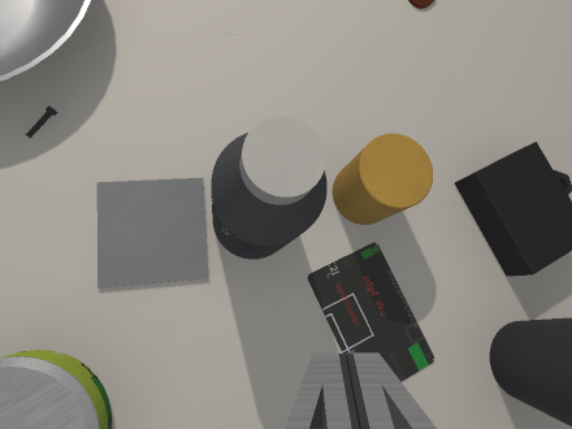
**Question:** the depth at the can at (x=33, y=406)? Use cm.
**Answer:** 20.4 centimeters

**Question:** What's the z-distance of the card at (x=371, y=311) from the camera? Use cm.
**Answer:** 27.4 centimeters

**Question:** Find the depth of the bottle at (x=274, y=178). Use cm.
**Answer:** 14.6 centimeters

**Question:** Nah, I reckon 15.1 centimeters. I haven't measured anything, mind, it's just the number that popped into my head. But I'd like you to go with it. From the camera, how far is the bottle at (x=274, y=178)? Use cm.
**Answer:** 14.6 centimeters

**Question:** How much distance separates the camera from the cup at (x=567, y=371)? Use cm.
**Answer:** 21.1 centimeters

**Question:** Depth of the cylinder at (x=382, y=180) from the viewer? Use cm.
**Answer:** 23.1 centimeters

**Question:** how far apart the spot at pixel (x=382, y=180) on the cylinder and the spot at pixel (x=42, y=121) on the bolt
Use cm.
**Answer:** 20.8 centimeters

